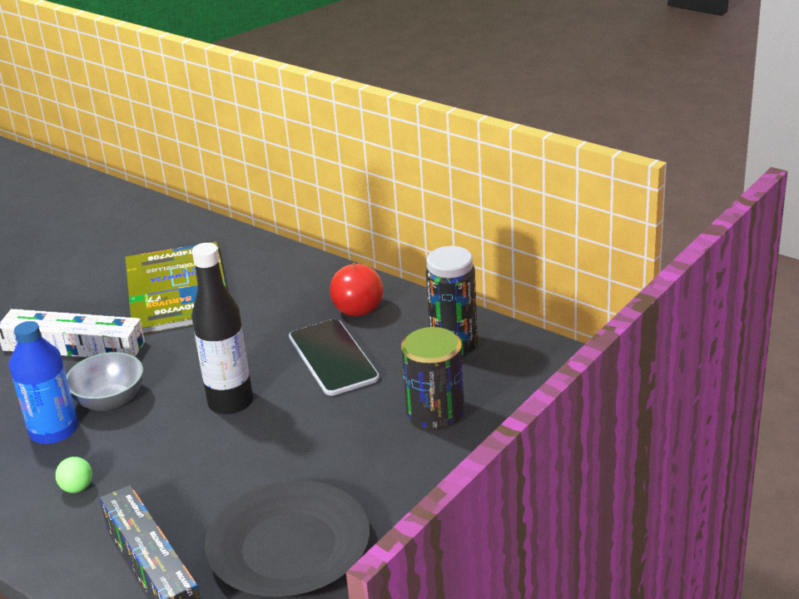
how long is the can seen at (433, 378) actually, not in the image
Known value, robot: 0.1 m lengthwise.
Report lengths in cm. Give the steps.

Actual size = 10.0 cm (as stated)
So the length is 10.0 cm.
